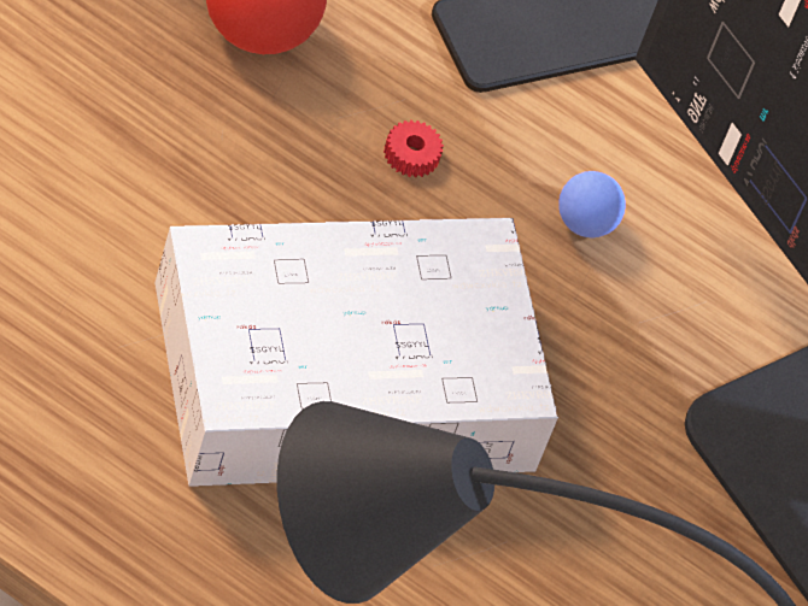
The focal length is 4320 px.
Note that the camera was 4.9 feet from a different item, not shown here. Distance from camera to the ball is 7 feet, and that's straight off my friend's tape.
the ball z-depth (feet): 7
